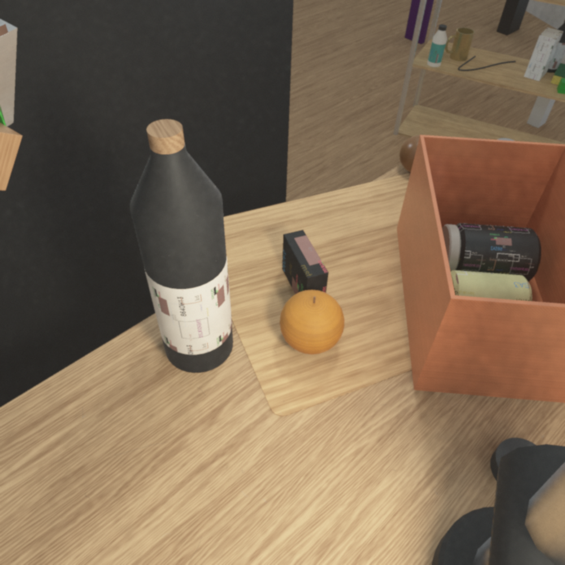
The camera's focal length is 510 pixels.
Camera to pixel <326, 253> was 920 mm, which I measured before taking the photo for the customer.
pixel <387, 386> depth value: 737 mm.
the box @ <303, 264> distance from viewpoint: 784 mm.
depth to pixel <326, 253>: 920 mm.
